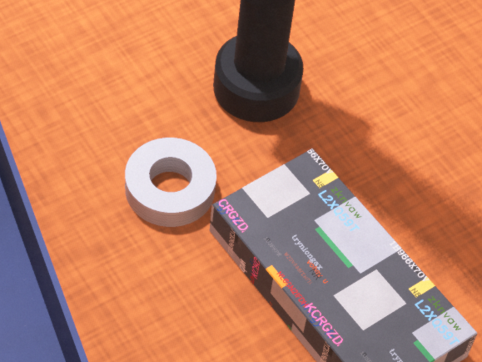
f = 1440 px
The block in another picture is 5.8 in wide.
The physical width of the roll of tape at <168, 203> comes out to 2.6 in.
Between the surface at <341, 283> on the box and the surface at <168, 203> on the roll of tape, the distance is 5.6 in.
